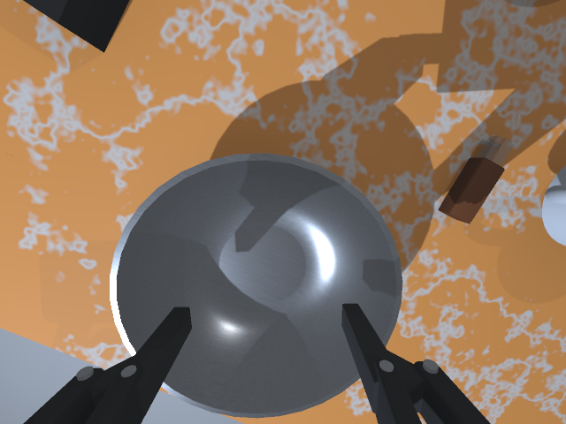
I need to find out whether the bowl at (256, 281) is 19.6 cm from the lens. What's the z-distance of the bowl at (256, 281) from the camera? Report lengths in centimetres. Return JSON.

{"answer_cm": 16.4}

